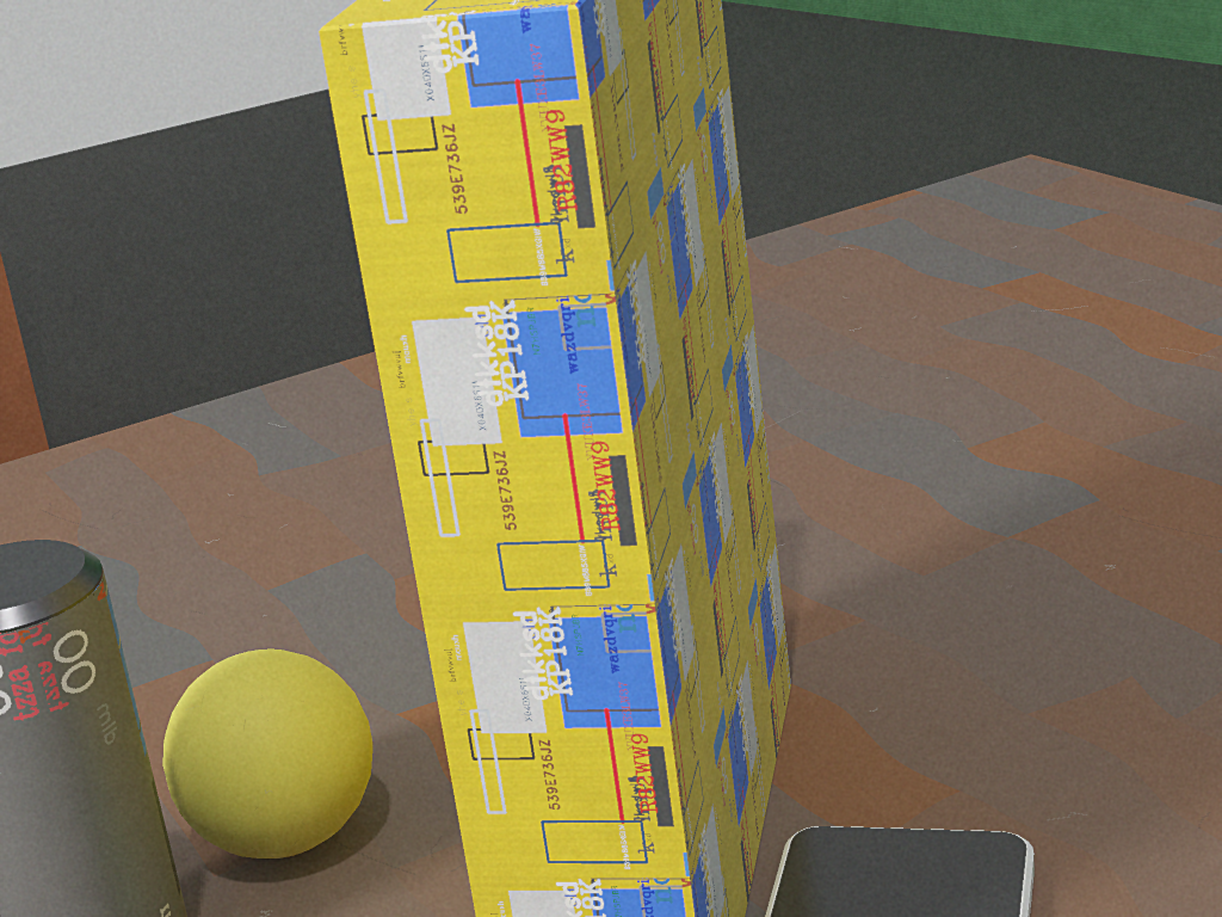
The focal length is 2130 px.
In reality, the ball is 6 cm wide.
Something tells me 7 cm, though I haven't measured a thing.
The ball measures 6 cm across.
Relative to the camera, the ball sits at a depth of 65 cm.
